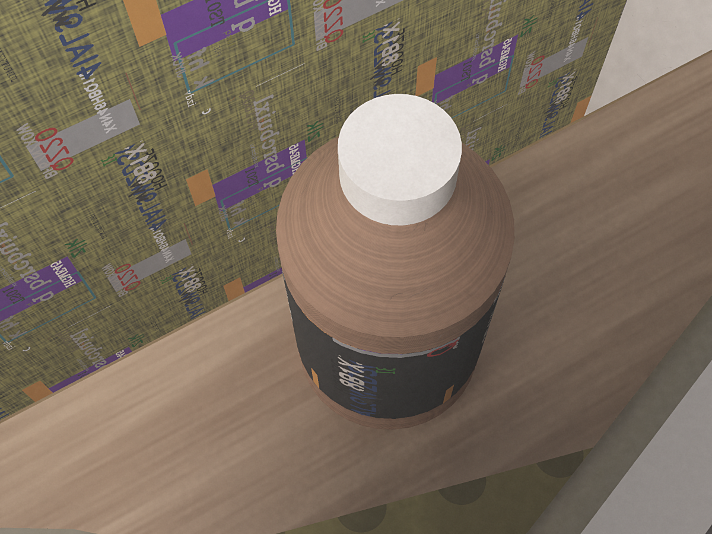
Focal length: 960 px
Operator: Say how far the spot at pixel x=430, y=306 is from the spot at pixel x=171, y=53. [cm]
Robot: 28.3 centimeters
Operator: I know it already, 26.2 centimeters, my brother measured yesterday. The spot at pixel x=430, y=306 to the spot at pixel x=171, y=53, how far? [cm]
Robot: 26.2 centimeters
